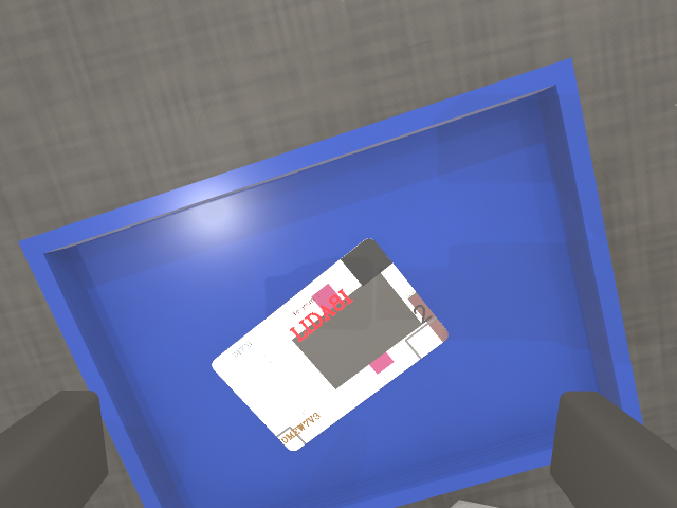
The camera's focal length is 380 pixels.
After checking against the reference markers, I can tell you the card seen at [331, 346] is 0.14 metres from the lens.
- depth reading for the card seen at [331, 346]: 0.14 metres.
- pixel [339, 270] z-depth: 0.135 metres.
